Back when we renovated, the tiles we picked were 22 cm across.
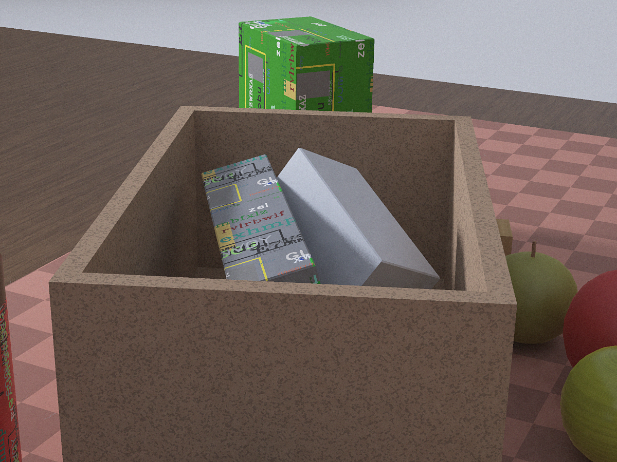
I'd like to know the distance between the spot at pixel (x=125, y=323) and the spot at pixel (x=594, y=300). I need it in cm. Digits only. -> 26.8
